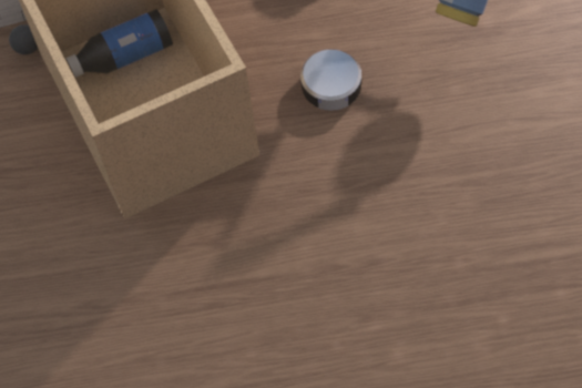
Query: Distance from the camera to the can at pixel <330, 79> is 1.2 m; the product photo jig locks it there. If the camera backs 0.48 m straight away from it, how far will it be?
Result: That comes to 1.68 m.
